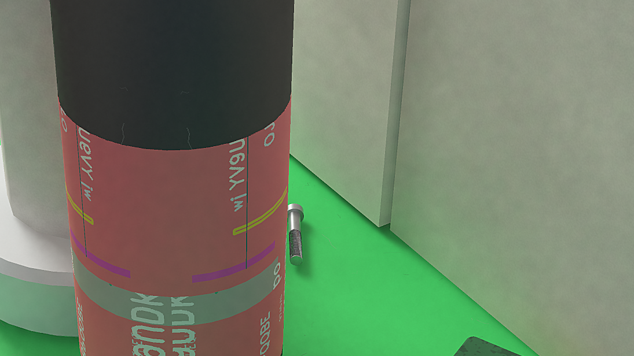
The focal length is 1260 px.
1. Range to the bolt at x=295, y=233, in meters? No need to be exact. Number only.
0.59
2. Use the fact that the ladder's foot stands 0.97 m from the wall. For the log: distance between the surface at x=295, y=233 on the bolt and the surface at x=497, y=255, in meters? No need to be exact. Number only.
0.1
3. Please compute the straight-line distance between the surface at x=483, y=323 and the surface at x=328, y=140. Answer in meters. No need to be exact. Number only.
0.12
